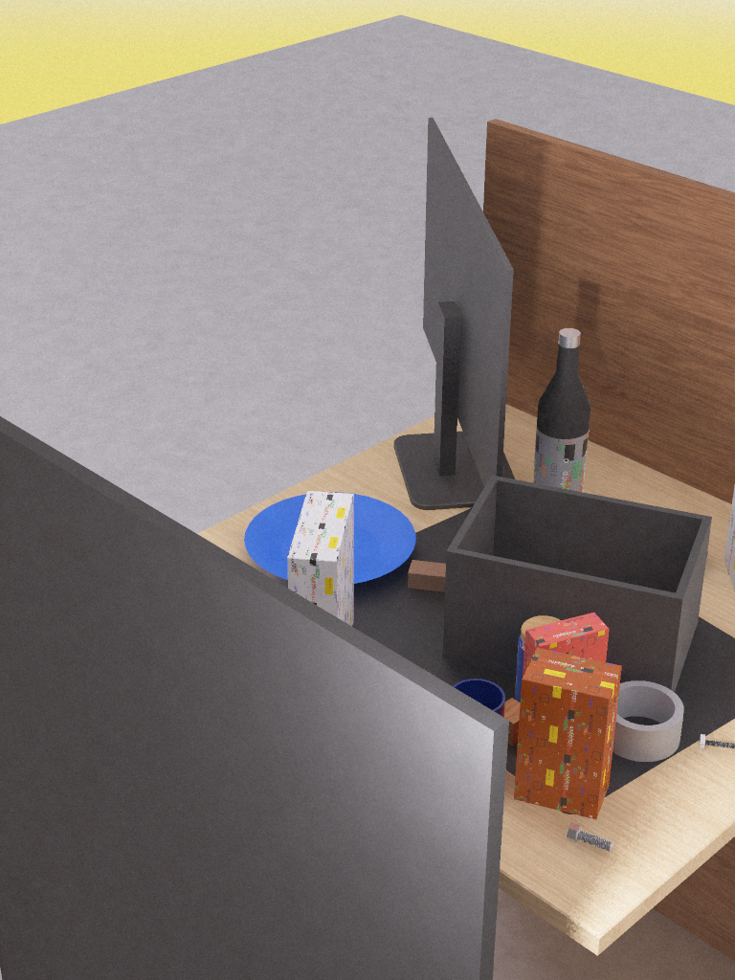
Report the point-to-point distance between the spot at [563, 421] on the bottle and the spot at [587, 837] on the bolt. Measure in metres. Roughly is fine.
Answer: 0.7
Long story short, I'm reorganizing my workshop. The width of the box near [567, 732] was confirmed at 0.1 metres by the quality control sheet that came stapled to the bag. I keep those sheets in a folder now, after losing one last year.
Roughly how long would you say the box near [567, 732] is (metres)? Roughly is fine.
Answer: 0.2
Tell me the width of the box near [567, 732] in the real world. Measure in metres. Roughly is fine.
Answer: 0.1
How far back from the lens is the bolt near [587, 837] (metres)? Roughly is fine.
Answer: 1.7
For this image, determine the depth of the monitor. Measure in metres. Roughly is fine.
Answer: 2.2
